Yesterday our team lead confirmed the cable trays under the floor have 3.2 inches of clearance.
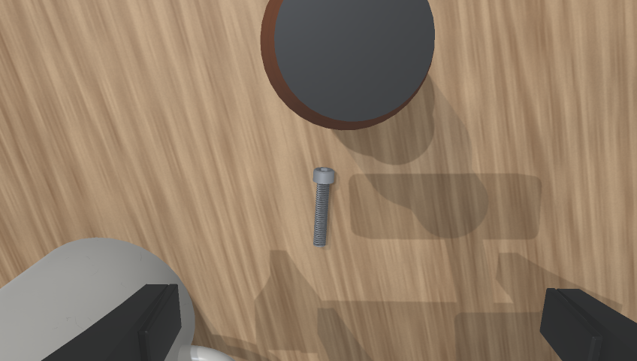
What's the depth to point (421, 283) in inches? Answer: 8.5
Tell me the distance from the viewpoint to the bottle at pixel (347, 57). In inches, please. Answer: 3.3
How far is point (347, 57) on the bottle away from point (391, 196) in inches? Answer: 5
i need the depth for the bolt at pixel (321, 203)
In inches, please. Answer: 7.8
